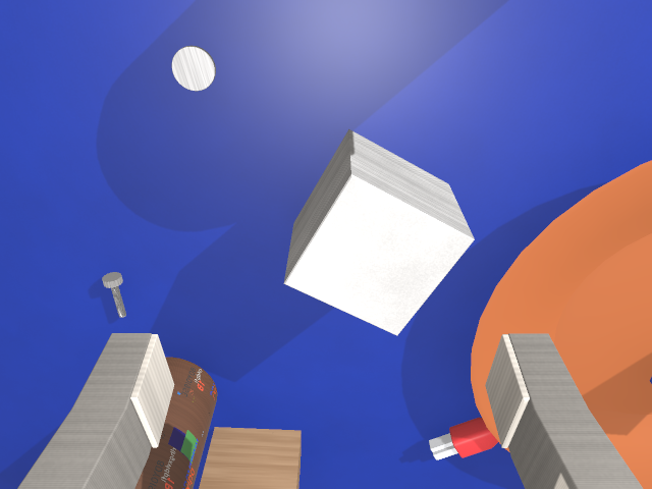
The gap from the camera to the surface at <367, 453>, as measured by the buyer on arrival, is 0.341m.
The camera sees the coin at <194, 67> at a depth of 0.219m.
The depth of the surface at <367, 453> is 0.341m.
